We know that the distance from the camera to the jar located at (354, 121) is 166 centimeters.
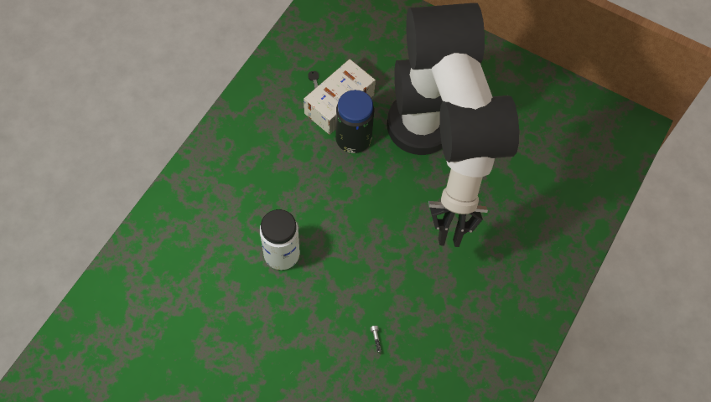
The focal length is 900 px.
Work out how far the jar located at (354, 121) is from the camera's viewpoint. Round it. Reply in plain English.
The answer is 166 centimeters.
